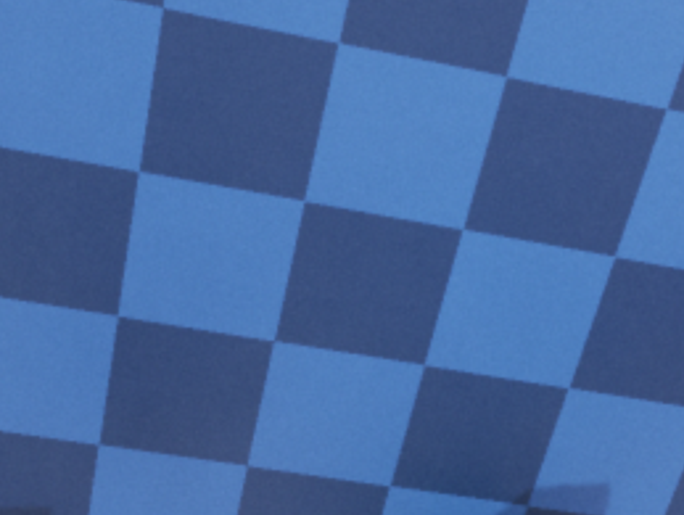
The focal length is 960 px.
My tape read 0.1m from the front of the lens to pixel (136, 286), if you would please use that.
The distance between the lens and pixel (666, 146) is 0.095m.
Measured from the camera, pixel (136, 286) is 0.1m away.
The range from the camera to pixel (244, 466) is 0.111m.
